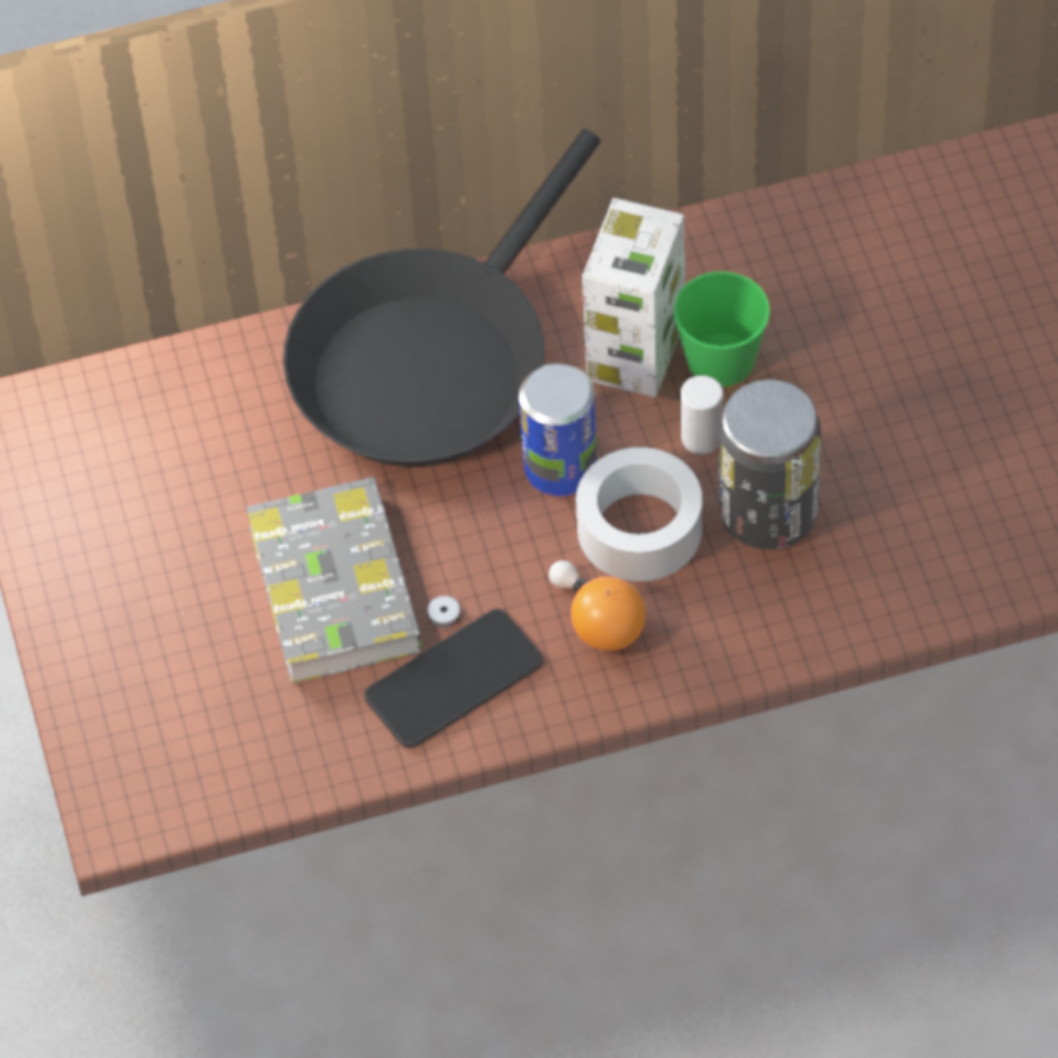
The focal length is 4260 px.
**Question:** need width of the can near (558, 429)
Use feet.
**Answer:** Looks like 0.2 feet.

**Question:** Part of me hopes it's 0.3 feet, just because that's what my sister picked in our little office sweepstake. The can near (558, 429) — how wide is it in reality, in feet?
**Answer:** It measures about 0.2 feet.

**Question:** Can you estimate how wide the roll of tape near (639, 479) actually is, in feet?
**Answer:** 0.4 feet wide.

